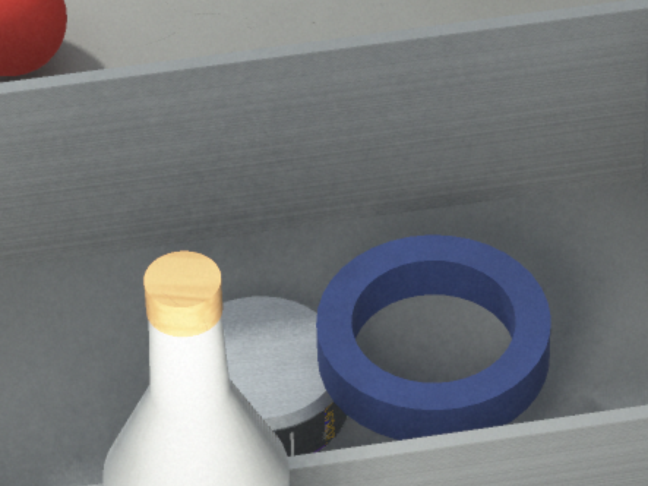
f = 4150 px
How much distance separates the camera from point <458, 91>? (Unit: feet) 6.5 feet
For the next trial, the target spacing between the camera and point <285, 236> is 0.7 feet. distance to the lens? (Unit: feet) 6.7 feet
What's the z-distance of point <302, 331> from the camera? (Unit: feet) 6.4 feet
